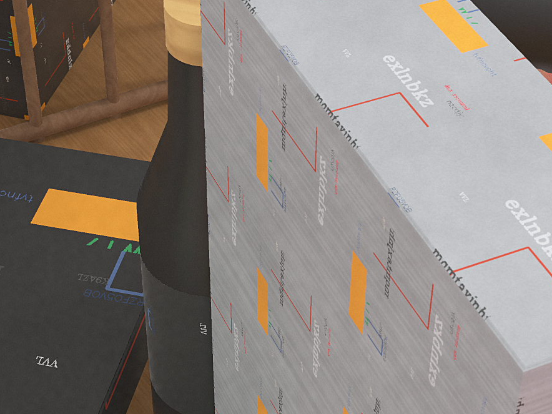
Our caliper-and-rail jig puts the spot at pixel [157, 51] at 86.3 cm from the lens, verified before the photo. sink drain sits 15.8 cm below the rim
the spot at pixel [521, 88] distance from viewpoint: 37.7 cm.
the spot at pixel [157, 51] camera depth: 86.3 cm.
